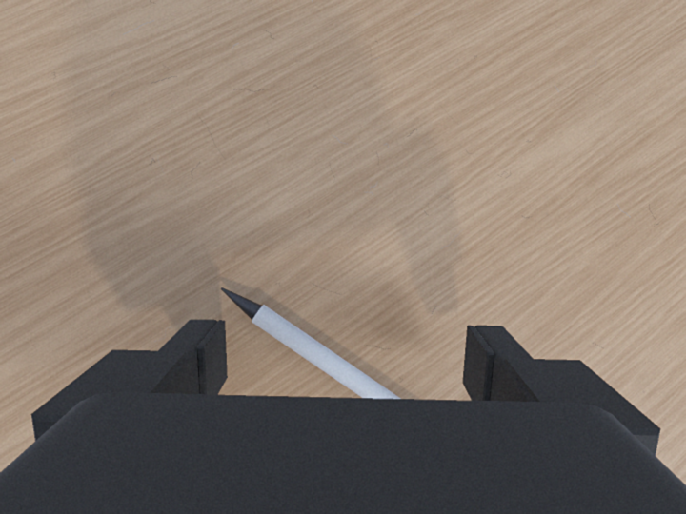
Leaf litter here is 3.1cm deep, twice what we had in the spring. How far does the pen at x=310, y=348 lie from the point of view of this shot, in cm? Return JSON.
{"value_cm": 16.6}
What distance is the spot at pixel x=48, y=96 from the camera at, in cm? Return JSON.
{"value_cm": 17.7}
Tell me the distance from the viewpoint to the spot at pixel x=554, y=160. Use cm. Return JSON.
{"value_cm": 20.6}
